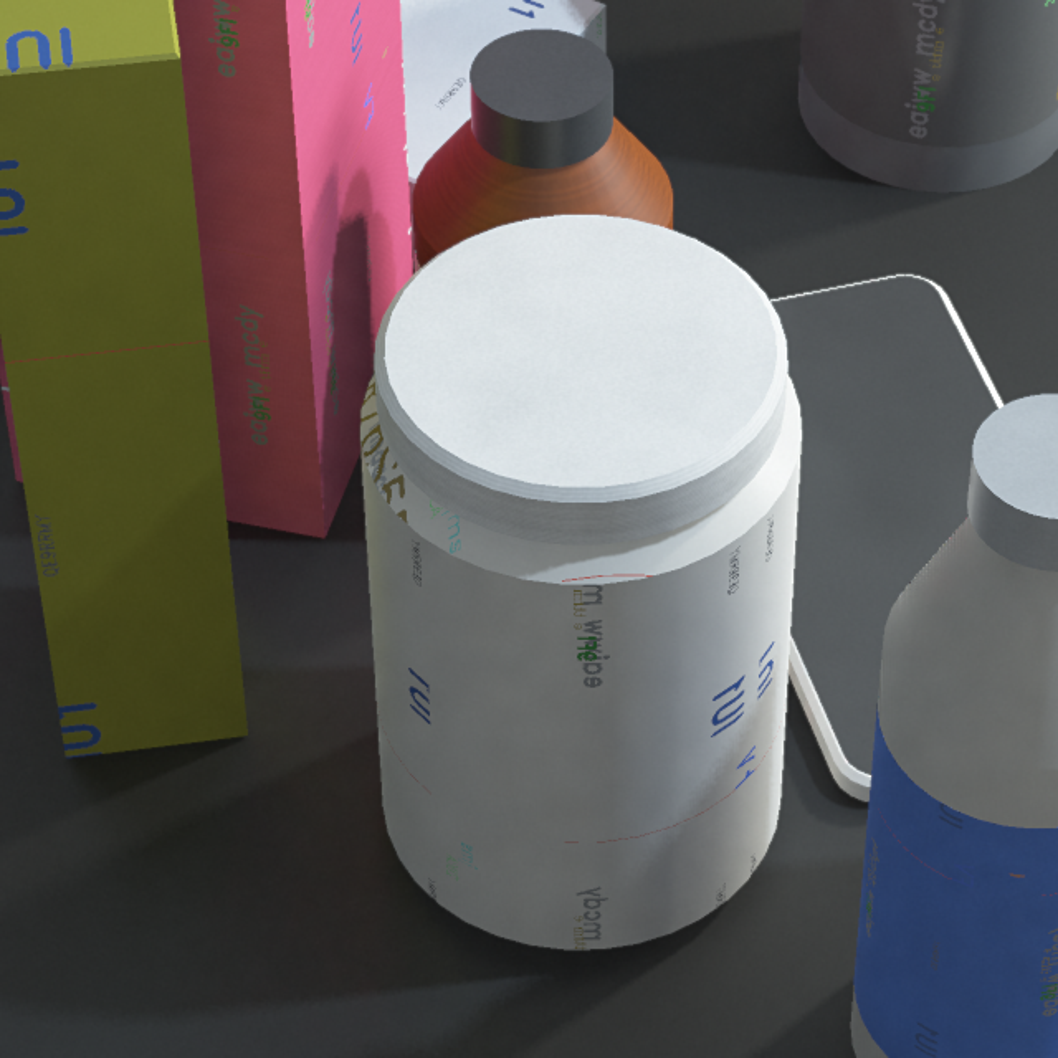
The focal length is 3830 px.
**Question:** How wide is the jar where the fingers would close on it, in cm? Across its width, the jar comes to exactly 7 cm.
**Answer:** 7 cm

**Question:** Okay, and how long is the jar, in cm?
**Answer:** 13 cm

